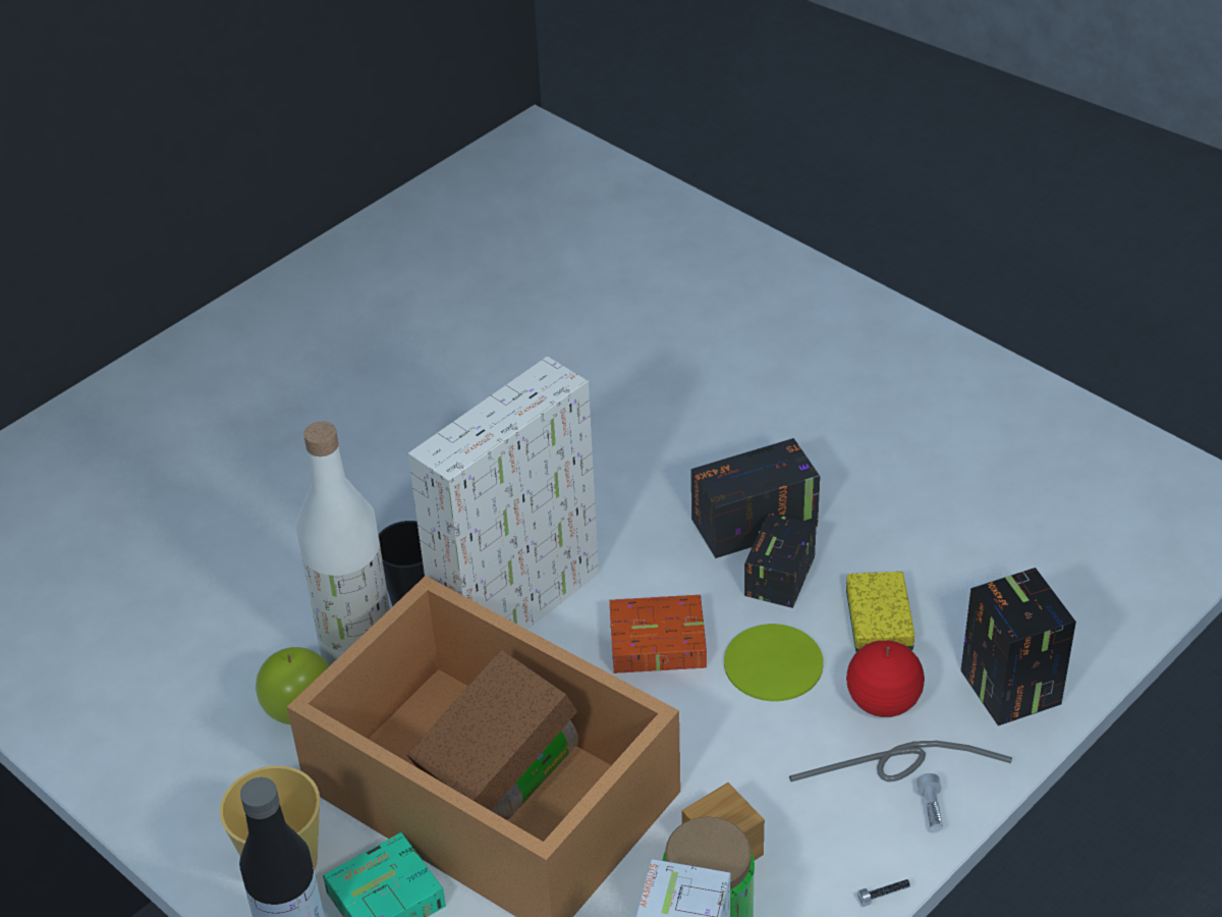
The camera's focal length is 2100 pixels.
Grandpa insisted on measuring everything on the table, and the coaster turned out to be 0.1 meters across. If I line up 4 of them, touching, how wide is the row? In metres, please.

0.4 meters

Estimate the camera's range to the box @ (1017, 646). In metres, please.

1.99 meters

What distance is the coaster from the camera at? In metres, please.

2.13 meters

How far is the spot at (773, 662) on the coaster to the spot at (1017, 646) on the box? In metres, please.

0.26 meters

